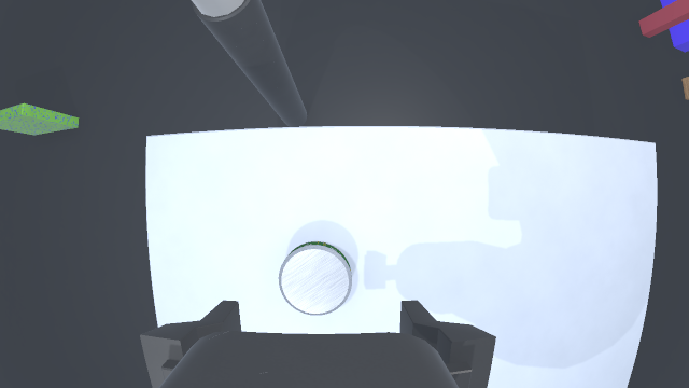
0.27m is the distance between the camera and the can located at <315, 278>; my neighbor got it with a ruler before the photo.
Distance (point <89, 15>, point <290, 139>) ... 1.184m.
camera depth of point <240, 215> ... 0.293m.
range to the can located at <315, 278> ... 0.27m.
